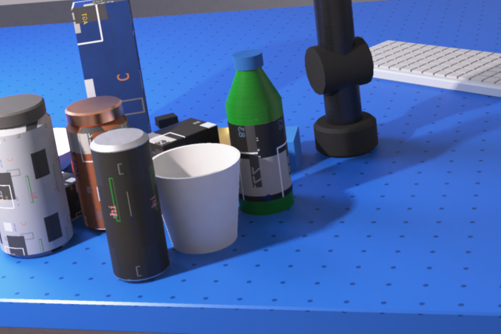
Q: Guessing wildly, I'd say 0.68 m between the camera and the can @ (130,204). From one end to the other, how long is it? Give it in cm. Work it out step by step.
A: Depth: about 90.9 cm
Endpoints: (117, 129), (142, 281)
Size in pixels = sqrt((142 - 117)^2 + (281 - 129)^2) = 154 px
Focal length: about 1010 px
True size = depth * size in pixels / focal length = 90.9 * 154 / 1010 = 13.9 cm
